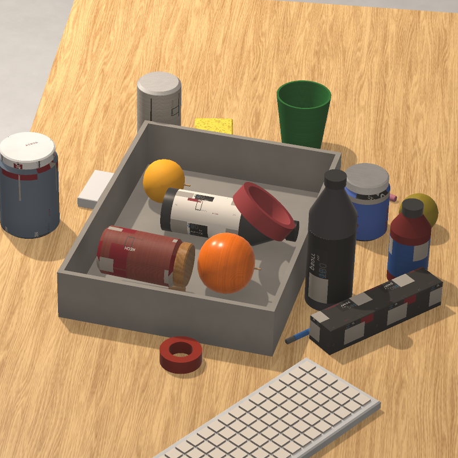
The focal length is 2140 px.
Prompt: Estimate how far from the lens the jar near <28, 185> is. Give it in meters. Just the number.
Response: 3

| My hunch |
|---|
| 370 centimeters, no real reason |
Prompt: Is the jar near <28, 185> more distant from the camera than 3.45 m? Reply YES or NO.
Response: NO

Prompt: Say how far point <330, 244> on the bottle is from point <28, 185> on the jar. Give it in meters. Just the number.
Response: 0.44

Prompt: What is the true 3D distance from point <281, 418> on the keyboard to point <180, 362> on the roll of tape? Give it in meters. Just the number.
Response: 0.17

